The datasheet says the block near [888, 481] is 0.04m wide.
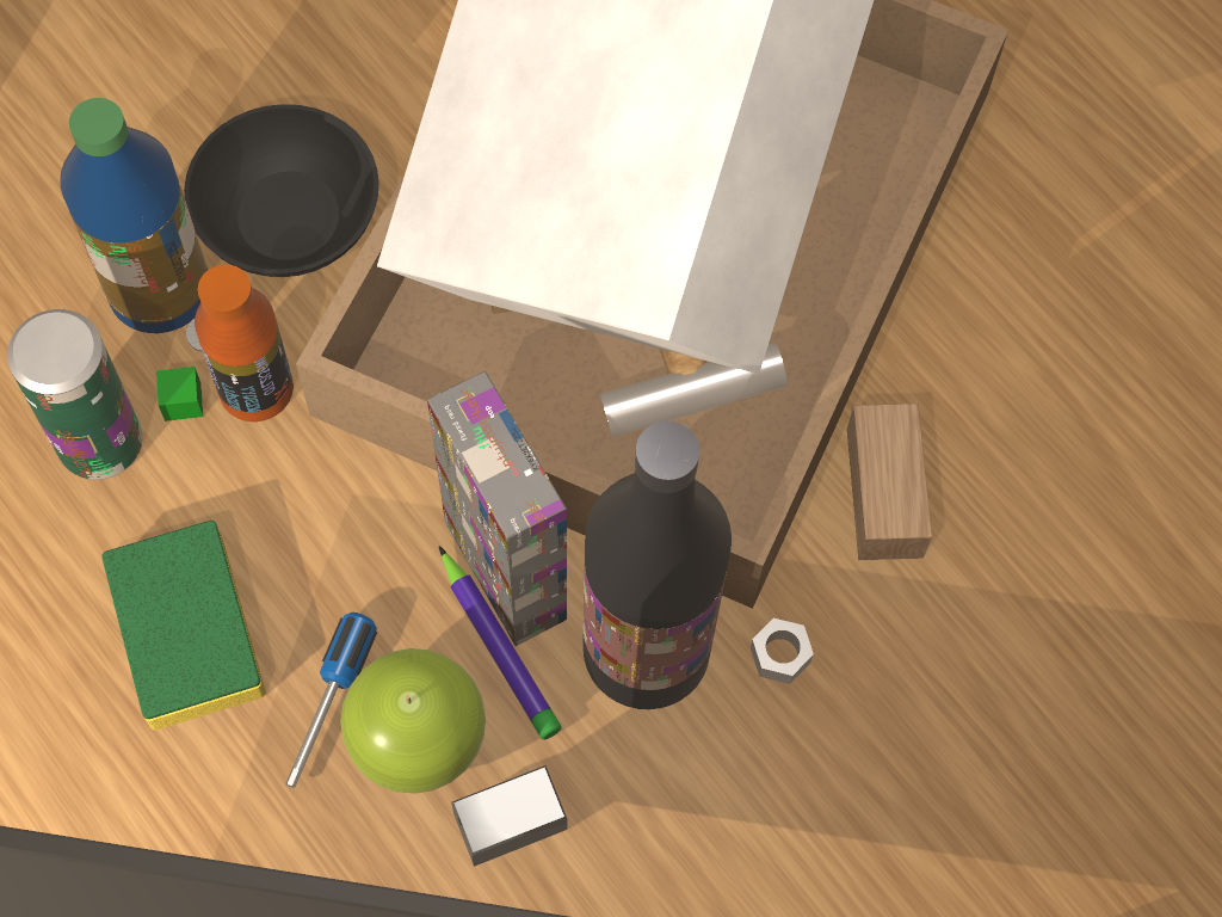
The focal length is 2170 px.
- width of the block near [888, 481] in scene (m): 0.04
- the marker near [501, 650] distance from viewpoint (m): 1.17
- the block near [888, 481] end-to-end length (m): 0.08
